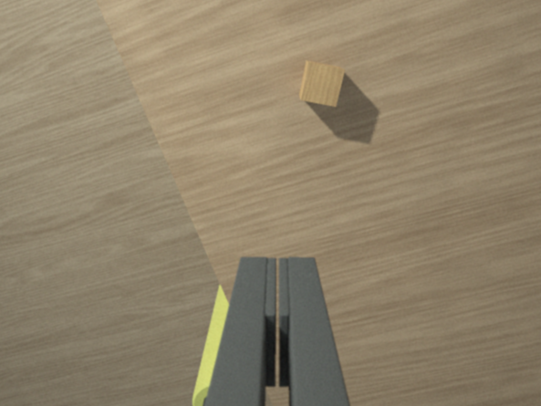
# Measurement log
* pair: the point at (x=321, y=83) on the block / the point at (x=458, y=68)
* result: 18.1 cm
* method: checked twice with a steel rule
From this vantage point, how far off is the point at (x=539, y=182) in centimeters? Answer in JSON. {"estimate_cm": 54.3}
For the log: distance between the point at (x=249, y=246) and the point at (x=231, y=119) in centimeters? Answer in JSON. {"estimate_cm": 19.5}
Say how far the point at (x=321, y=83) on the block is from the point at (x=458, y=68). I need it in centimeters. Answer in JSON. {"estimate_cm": 18.1}
